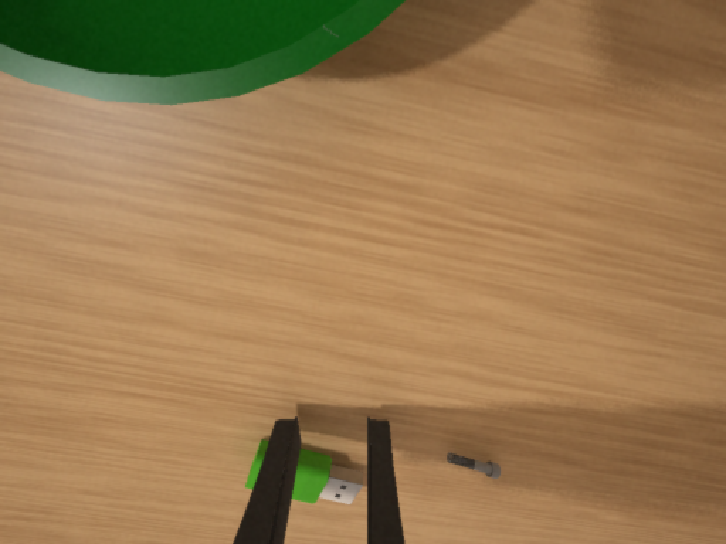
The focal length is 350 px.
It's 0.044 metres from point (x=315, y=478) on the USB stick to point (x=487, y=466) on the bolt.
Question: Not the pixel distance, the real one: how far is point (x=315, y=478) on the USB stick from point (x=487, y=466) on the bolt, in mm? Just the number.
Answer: 44

